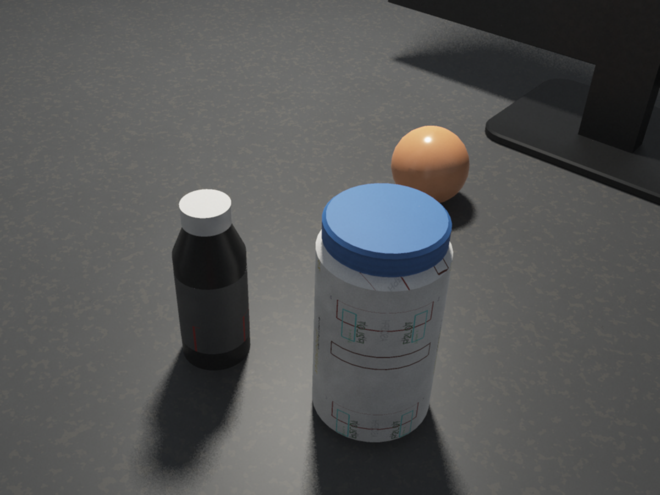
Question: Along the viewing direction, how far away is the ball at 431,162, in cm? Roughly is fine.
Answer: 62

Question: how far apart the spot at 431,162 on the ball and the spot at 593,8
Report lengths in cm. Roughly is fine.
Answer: 24

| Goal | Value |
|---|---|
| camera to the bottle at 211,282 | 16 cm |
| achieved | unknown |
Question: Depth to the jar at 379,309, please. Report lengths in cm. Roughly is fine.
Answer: 38

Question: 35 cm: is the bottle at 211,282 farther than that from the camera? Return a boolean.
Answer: True

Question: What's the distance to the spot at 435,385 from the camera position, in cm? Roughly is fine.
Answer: 49

